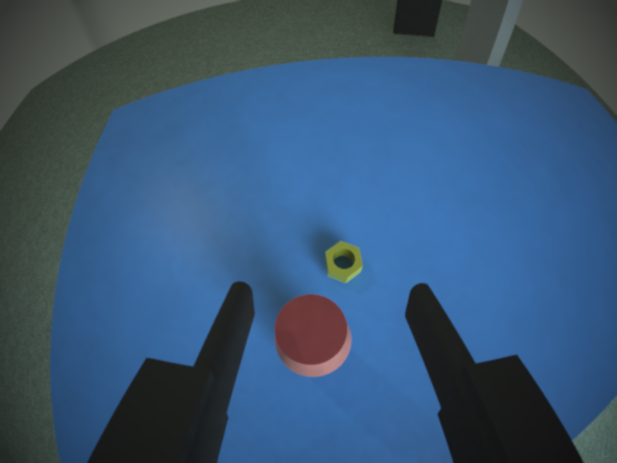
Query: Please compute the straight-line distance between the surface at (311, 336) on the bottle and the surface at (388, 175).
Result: 256 mm
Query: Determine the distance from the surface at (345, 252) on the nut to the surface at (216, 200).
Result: 161 mm
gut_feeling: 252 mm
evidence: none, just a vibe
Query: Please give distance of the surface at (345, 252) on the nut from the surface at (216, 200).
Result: 161 mm
